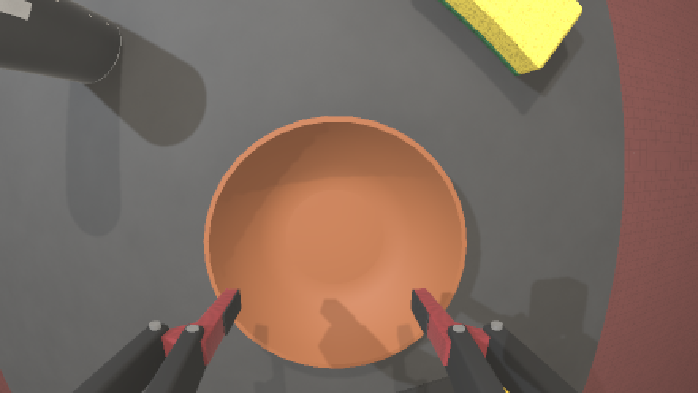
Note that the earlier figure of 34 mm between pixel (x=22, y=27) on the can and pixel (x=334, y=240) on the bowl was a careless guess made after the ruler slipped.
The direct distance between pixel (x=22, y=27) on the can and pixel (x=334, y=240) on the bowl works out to 226 mm.
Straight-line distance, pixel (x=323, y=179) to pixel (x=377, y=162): 36 mm.
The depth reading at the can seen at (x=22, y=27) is 102 mm.
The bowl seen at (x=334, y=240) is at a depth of 224 mm.
